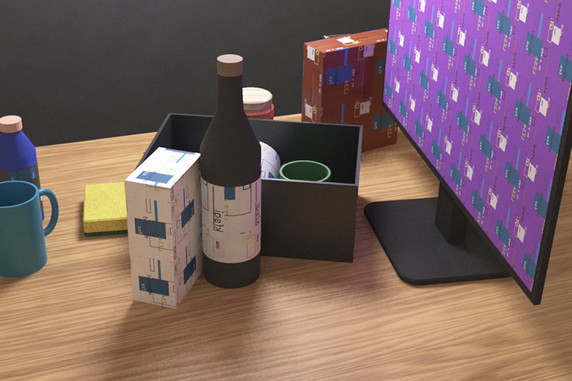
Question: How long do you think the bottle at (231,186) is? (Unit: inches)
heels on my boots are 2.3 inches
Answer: 12.1 inches.

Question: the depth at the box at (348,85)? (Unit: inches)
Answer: 54.9 inches.

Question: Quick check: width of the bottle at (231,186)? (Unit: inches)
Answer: 2.9 inches.

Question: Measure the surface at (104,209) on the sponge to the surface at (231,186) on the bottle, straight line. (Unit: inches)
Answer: 10.9 inches.

